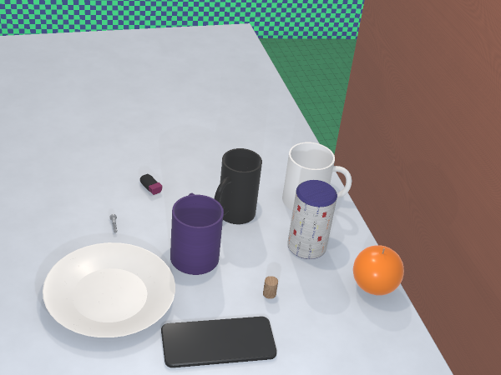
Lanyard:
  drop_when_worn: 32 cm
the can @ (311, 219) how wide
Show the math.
Depth ≈ 129.9 cm
Opposite edges: (292, 215), (331, 223)
Span in pixels = √((331 - 292)² + (223 - 215)²) = 40 px
Focal length ≈ 810 px
Actual span = depth · span in pixels / focal length = 129.9 · 40 / 810 = 6.4 cm
